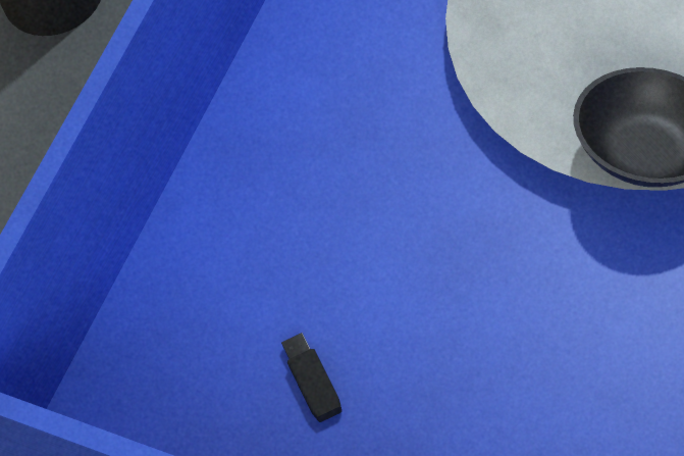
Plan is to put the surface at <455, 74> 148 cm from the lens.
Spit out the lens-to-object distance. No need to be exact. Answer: The camera is 129 cm from the surface at <455, 74>.
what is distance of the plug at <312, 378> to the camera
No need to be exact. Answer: 120 cm.
